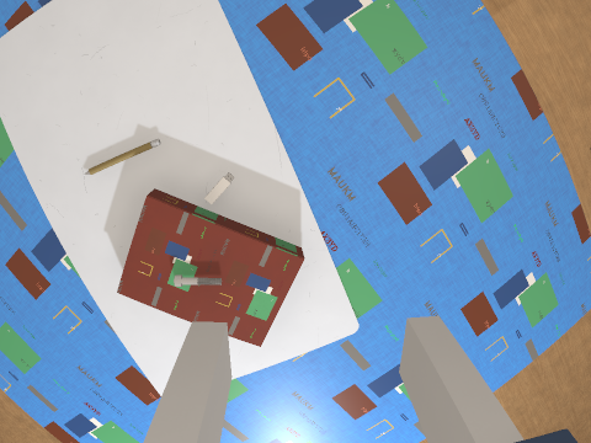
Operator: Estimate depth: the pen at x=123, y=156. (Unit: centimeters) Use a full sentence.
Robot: Relative to the camera, the pen at x=123, y=156 sits at a depth of 39cm.
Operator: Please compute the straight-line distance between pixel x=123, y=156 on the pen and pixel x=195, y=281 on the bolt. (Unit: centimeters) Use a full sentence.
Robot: Going straight from pixel x=123, y=156 on the pen to pixel x=195, y=281 on the bolt covers 15.3cm.
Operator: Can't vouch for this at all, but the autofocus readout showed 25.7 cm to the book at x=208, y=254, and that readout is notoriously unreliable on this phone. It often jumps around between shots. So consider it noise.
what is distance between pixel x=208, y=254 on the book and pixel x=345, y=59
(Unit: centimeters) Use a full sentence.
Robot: The direct distance between pixel x=208, y=254 on the book and pixel x=345, y=59 works out to 24.9cm.
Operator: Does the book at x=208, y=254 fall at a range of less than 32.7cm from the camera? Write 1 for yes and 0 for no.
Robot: 0
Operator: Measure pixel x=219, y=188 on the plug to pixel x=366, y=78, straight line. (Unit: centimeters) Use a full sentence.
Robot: A string stretched from pixel x=219, y=188 on the plug to pixel x=366, y=78 would measure 19.5cm.
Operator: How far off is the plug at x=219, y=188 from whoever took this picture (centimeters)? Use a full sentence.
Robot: The plug at x=219, y=188 has a depth from the camera of 41.2cm.
